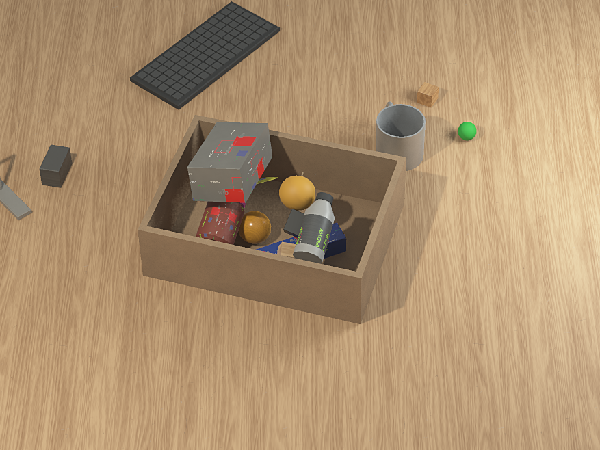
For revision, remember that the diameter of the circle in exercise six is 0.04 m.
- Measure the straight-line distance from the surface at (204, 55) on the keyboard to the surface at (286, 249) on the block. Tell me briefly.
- Straight line: 0.6 m.
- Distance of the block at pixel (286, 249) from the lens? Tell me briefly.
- It's 3.08 m away.
